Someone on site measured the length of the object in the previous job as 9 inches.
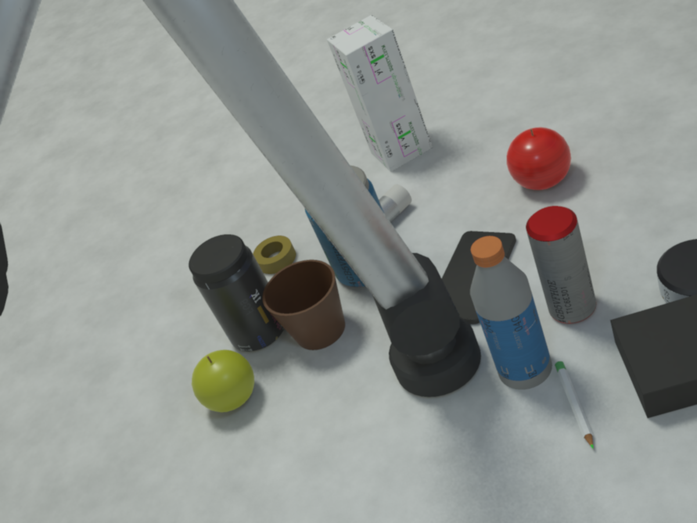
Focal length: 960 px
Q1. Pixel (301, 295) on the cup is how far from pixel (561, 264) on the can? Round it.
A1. I'd say 13 inches.

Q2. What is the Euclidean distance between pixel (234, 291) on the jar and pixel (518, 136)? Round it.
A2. The distance is about 16 inches.

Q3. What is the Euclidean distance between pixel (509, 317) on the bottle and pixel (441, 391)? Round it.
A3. Somewhere around 5 inches.

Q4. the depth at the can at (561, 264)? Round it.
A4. I'd estimate 39 inches.

